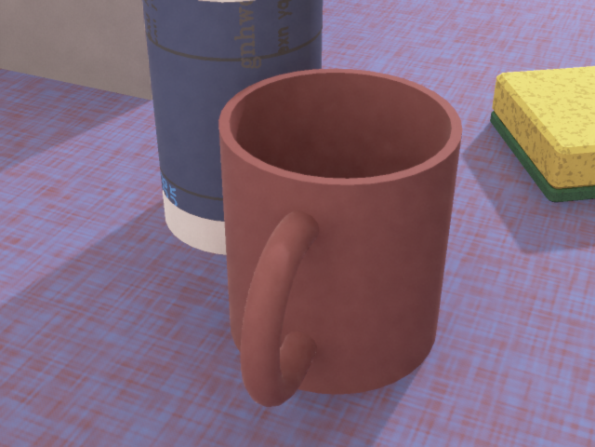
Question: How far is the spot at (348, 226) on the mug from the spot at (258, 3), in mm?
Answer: about 83 millimeters

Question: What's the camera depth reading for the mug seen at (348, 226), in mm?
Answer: about 223 millimeters

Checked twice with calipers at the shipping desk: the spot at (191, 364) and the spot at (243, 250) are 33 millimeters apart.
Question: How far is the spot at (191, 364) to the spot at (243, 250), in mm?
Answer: 33 millimeters

